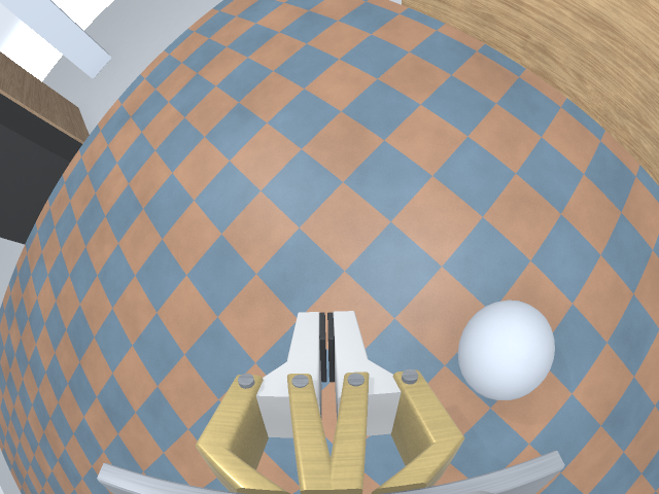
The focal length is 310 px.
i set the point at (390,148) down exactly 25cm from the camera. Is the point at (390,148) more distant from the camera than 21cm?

yes

